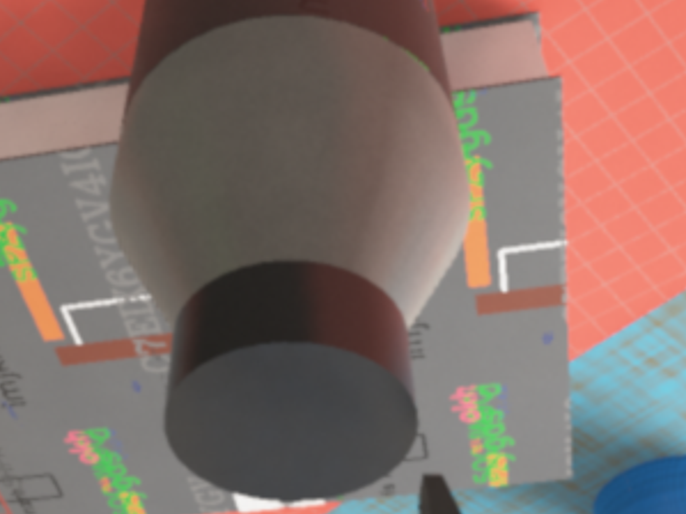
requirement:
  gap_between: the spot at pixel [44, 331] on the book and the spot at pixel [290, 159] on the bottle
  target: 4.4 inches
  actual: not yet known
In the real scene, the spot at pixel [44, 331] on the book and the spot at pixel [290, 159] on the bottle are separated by 5.7 inches, point to point.
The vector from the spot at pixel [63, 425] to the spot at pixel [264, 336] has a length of 7.1 inches.
